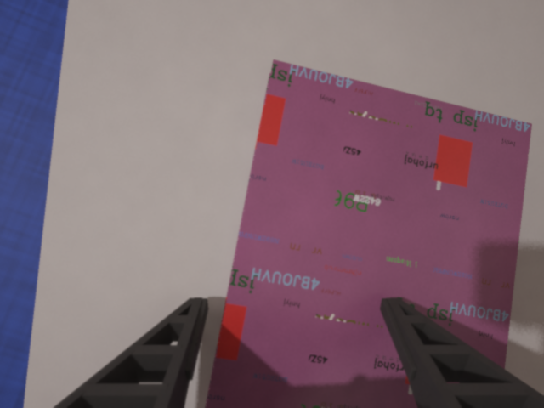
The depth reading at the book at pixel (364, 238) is 5.4 in.
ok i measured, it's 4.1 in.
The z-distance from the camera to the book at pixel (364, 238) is 4.1 in.
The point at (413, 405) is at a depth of 4 in.
